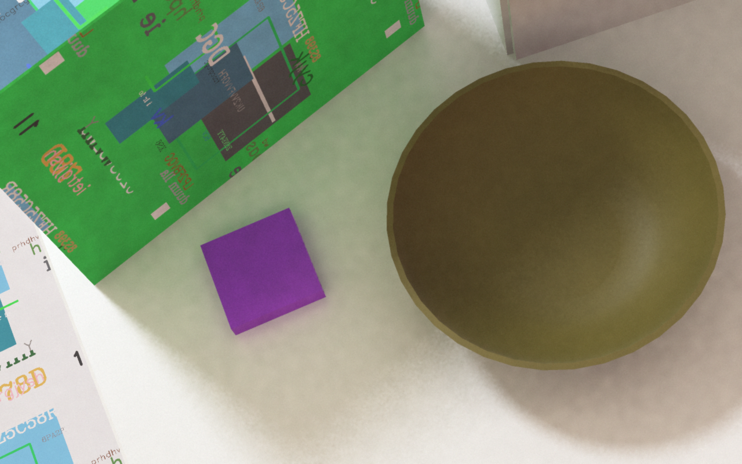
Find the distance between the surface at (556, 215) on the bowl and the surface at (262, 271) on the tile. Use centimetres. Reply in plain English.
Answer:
I get 14.4 centimeters.
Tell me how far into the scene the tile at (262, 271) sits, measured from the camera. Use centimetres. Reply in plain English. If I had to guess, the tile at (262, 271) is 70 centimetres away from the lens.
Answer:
About 68 centimeters from the camera.
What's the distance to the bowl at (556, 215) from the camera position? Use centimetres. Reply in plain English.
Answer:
About 67.3 centimeters.
